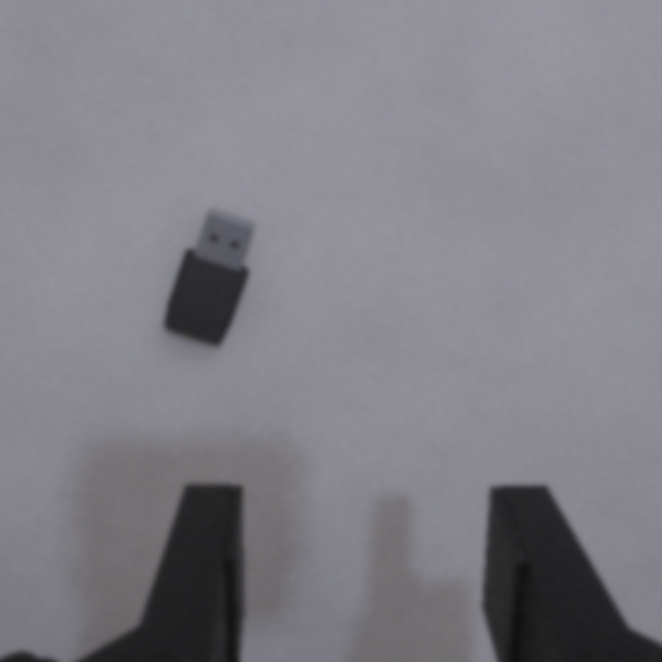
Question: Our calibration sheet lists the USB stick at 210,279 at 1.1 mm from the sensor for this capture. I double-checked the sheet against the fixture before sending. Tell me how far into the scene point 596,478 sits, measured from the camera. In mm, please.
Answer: That's 261 mm.

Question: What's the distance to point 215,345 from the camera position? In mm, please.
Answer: 244 mm.

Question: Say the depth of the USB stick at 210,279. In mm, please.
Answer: I think there's been a mix-up: it looks like 229 mm, not 1.1 mm.

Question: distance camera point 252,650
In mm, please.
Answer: It's about 286 mm away.

